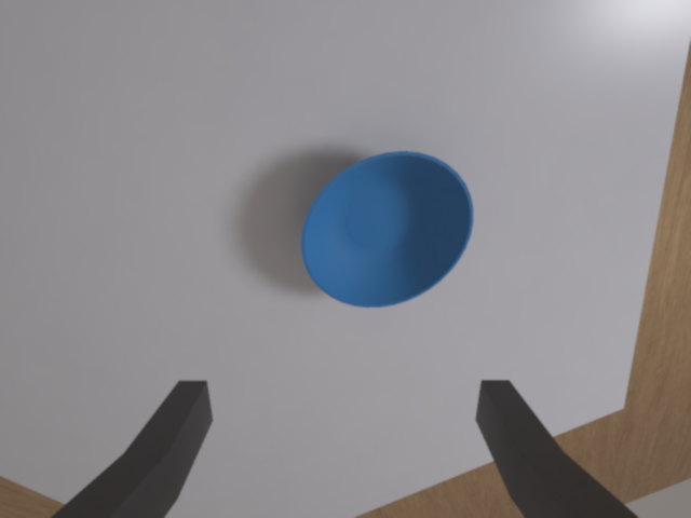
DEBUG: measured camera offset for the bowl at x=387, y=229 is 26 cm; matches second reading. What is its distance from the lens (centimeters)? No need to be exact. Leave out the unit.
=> 26
